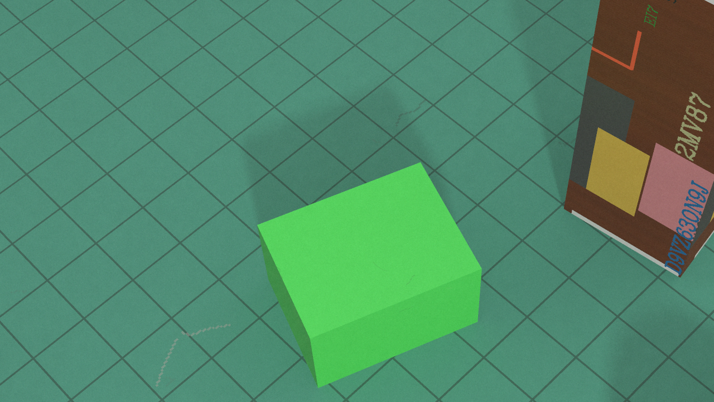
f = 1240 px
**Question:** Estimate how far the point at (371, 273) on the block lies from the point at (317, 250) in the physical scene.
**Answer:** Roughly 0.014 m.

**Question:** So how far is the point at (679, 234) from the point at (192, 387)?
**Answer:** Roughly 0.126 m.

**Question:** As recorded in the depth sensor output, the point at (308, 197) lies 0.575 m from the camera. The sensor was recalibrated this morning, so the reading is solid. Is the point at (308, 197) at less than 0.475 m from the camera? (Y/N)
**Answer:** N.

